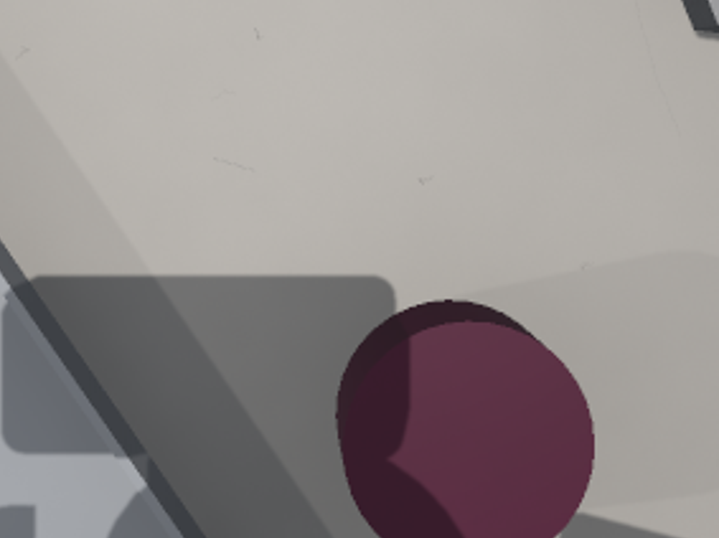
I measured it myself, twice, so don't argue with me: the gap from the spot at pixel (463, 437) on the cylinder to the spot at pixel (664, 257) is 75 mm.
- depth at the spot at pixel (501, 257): 337 mm
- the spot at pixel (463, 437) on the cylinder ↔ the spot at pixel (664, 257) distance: 75 mm
